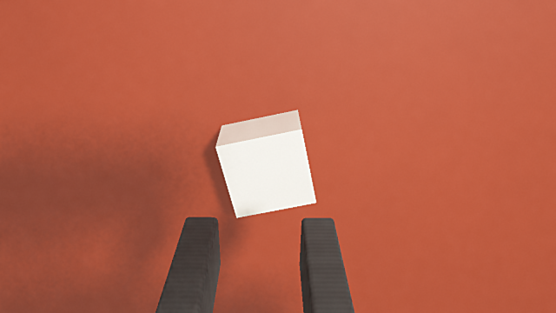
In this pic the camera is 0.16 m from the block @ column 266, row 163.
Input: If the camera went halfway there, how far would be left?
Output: 0.08 m
